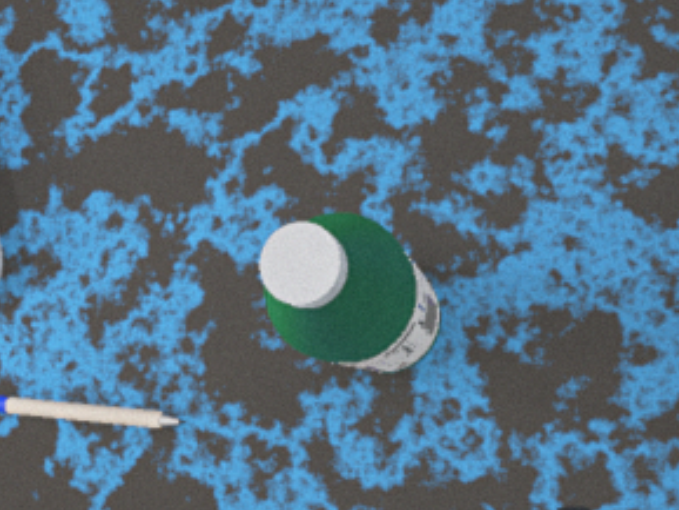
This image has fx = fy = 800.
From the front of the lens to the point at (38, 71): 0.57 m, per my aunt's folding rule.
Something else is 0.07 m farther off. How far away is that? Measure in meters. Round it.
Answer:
0.64 m
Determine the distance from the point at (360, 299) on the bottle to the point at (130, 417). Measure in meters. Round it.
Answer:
Roughly 0.25 m
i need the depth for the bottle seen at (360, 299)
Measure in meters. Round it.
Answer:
Roughly 0.32 m
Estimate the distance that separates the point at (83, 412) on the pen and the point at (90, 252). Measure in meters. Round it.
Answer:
Roughly 0.11 m
